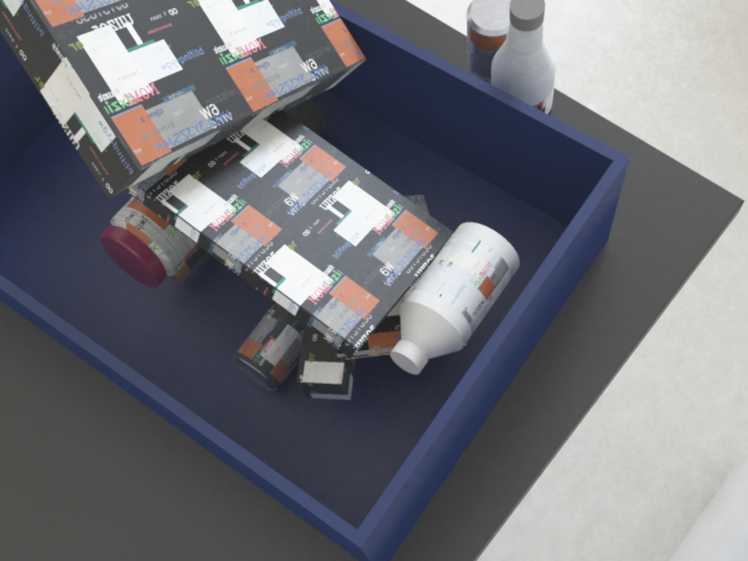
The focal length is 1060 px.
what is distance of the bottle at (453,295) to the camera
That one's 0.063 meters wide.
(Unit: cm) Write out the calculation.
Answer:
True size = 6.3 cm, as given
Opposite edges: (419, 279), (480, 322)
Apparent size = √((480 - 419)² + (322 - 279)²) = 75 px
Depth = focal length × true size / apparent size = 1060 × 6.3 / 75 = 89.0 cm
